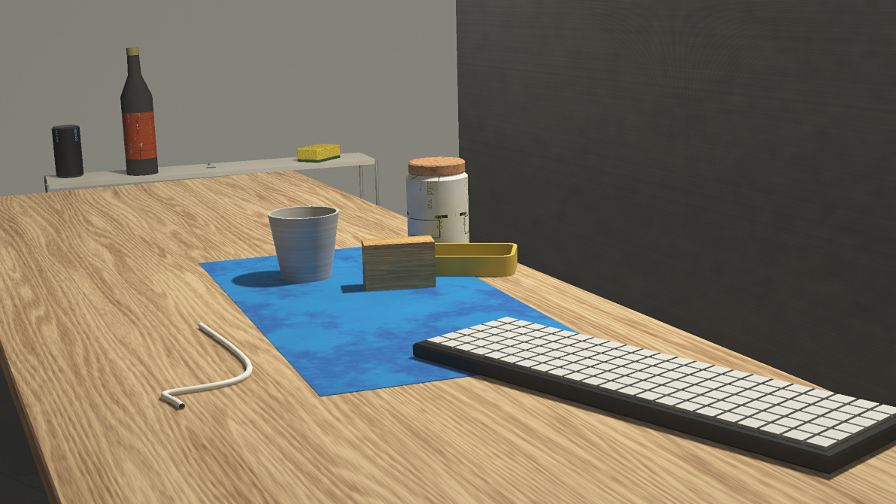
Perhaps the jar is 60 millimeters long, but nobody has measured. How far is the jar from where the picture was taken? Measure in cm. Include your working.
Real span ~ 10.8 cm
Opposite edges: (436, 157), (438, 242)
Span in pixels = sqrt((438 - 436)**2 + (242 - 157)**2) = 85 px
Focal length ~ 1280 px
Distance from the camera = focal length * real span / span in pixels = 1280 * 10.8 / 85 = 162.6 cm
